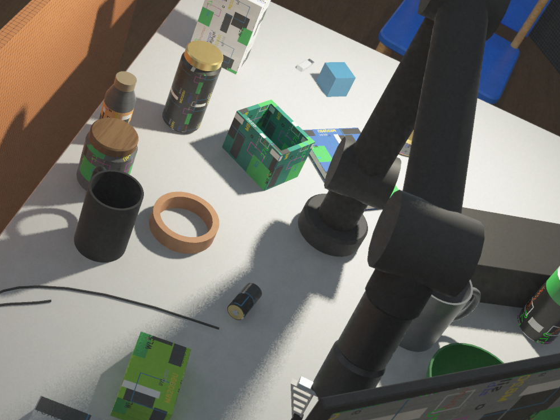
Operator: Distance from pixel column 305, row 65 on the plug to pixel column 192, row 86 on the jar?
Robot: 0.362 meters
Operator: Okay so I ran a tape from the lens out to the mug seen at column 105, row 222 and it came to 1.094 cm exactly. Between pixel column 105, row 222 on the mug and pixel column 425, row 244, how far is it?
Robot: 0.455 meters
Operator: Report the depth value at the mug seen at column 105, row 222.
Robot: 1.094 cm can't be right. It looks like about 1.094 meters.
